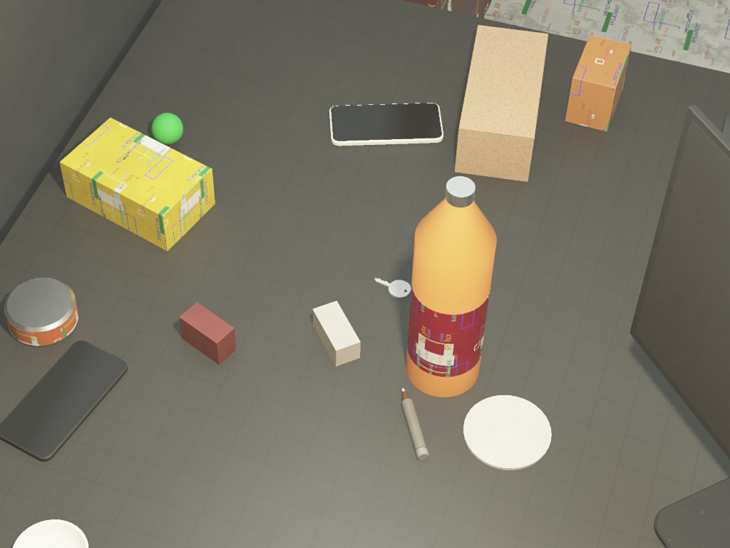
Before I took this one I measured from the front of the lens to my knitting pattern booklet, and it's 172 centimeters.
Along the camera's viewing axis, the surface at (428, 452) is 163 centimeters out.
